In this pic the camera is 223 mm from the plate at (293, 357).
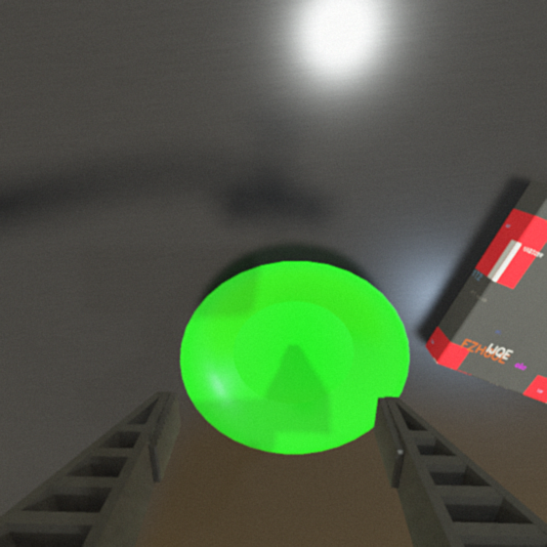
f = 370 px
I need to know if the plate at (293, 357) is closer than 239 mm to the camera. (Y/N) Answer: Y
